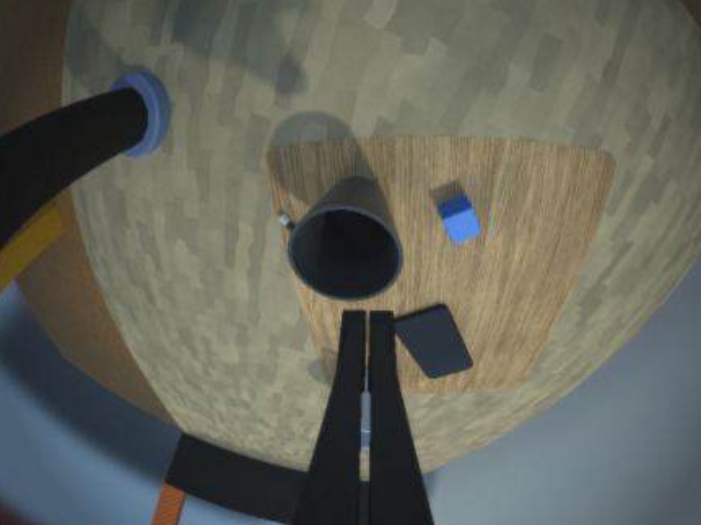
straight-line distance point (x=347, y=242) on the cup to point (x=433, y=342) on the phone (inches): 7.4
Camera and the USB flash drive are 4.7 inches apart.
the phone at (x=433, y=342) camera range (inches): 13.6
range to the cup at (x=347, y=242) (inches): 9.9
